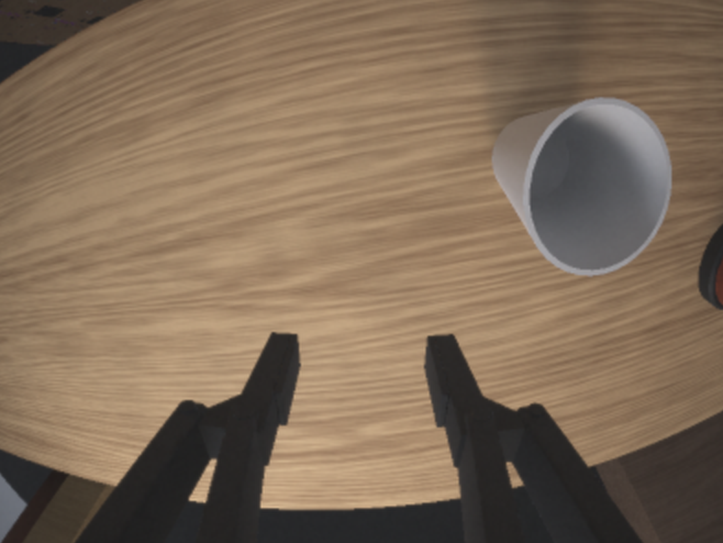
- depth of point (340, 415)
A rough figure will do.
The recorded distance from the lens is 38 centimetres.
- You said it's 38 centimetres.
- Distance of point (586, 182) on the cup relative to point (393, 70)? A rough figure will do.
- 16 centimetres
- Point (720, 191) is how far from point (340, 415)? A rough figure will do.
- Straight line: 44 centimetres.
